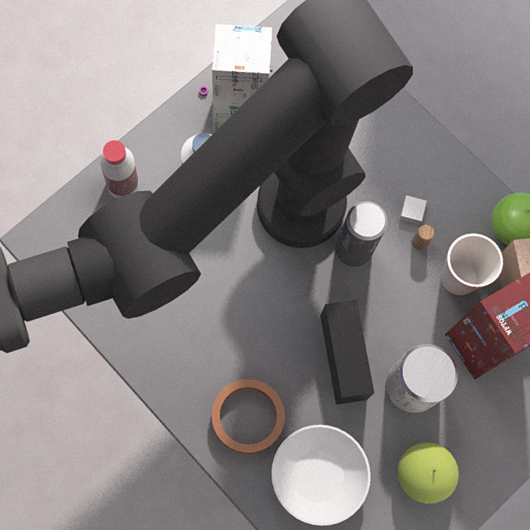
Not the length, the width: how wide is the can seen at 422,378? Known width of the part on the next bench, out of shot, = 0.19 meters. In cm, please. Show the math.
Depth ≈ 124.5 cm
Edge pixels: (401, 358), (442, 399)
Size in the image = √((442 - 401)² + (399 - 358)²) = 58 px
Focal length ≈ 990 px
Real size = depth × size in the image / focal length = 124.5 × 58 / 990 = 7.3 cm
